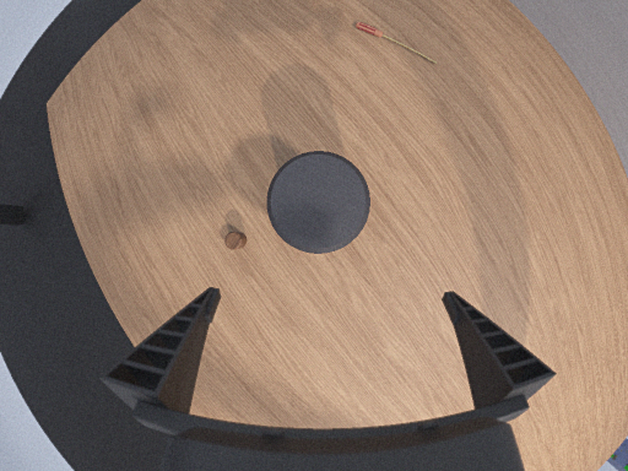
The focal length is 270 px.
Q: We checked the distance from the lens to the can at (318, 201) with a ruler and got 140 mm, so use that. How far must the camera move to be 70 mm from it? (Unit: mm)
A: That comes to 70 mm.
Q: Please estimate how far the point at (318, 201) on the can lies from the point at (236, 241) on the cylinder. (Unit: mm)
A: I get 101 mm.
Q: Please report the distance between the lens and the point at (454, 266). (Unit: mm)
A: 217 mm from the camera.
